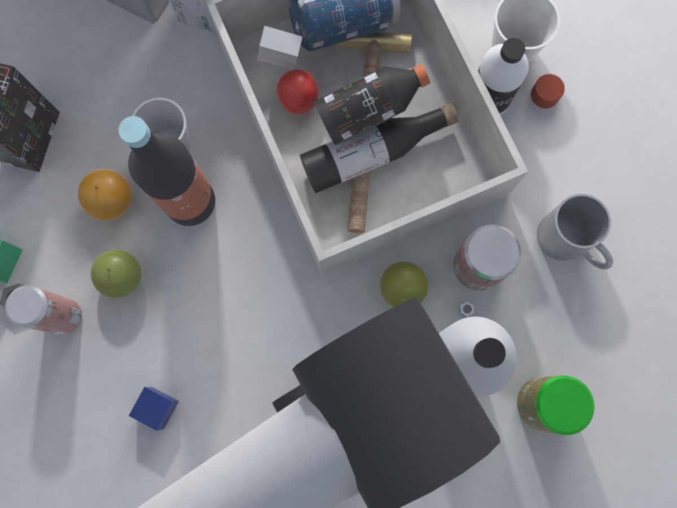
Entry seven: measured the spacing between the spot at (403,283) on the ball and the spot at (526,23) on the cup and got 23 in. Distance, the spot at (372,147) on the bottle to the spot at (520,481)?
26.1 in
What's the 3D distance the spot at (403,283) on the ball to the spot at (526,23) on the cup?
23 in
